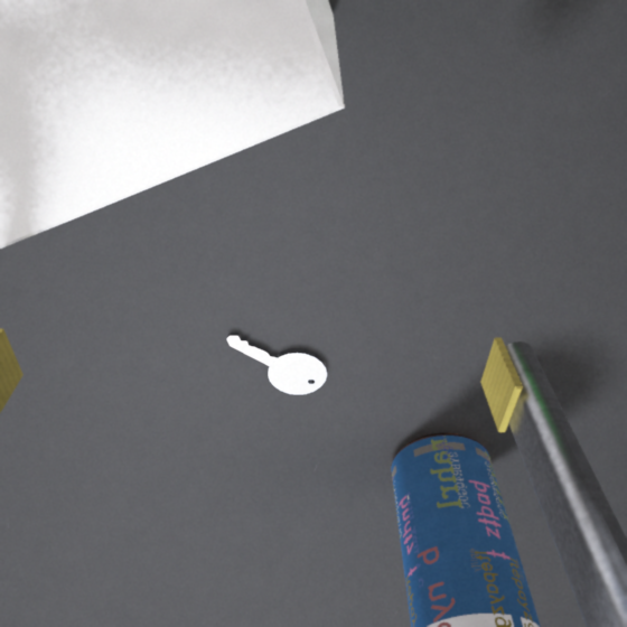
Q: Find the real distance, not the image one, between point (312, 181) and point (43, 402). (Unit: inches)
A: Roughly 7.1 inches
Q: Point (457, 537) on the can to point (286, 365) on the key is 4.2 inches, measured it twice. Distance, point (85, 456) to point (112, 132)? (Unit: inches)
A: Roughly 9.7 inches
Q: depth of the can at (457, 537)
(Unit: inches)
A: Roughly 9.2 inches
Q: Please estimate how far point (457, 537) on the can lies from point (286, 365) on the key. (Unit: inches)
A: 4.2 inches
